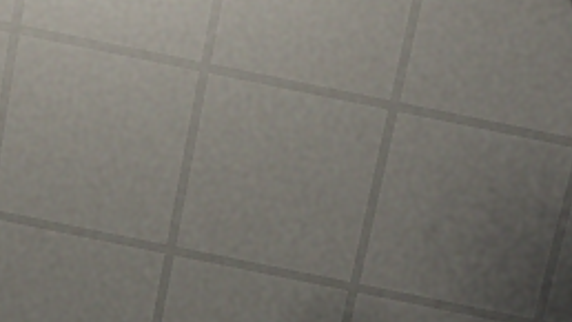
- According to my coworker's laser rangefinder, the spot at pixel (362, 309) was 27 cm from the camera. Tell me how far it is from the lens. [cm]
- 27 centimetres
